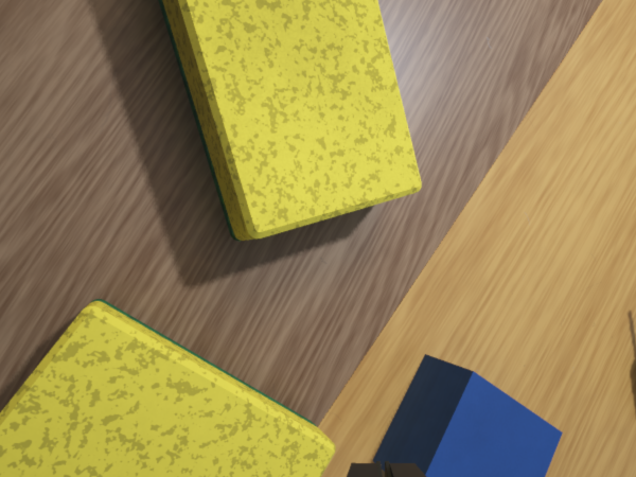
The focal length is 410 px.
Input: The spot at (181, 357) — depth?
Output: Looks like 12.9 centimetres.
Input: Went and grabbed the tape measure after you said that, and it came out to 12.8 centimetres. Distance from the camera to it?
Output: I'll go with the given 12.8 centimetres.
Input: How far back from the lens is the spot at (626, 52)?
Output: That's 25.7 centimetres.
